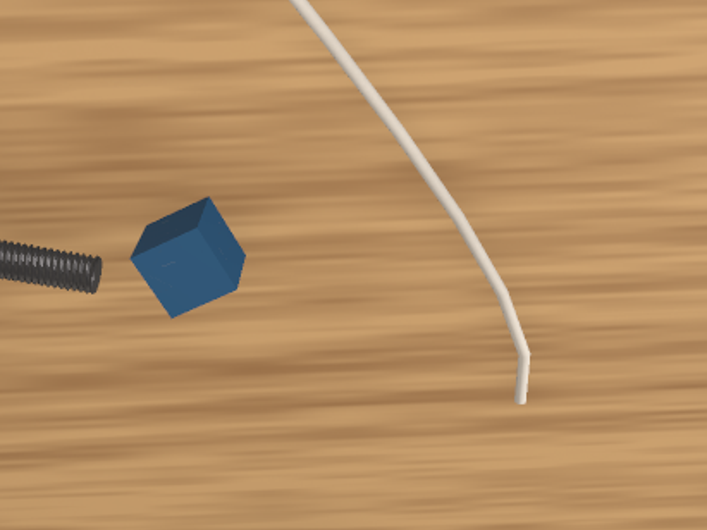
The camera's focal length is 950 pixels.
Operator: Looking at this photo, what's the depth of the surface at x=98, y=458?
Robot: Approx. 28.5 centimetres.
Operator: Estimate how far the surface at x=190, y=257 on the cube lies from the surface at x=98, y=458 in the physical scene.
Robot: Approx. 8.7 centimetres.
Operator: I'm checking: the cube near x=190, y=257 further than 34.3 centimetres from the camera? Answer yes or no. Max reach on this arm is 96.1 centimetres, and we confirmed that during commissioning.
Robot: No.
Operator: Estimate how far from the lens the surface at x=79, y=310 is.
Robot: Approx. 26.2 centimetres.
